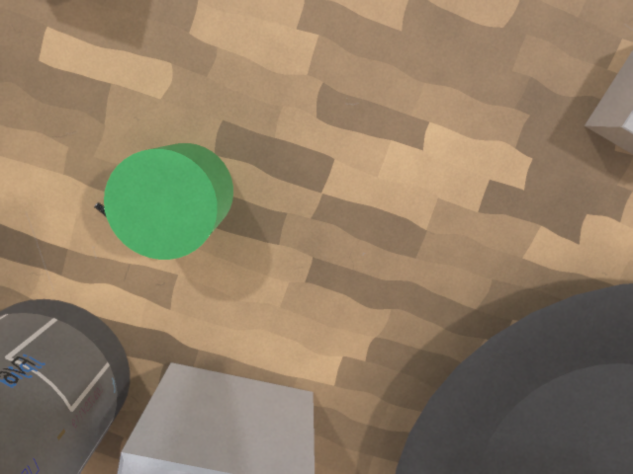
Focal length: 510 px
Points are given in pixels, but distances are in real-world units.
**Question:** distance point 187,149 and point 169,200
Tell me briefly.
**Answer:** I get 2.1 centimeters.

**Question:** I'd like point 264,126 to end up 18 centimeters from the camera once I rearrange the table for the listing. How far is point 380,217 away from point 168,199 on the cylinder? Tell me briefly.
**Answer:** About 8 centimeters, straight-line.

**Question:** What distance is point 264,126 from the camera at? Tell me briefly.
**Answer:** Around 18.7 centimeters.

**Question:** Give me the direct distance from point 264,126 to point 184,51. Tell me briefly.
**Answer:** It's about 3.8 centimeters.

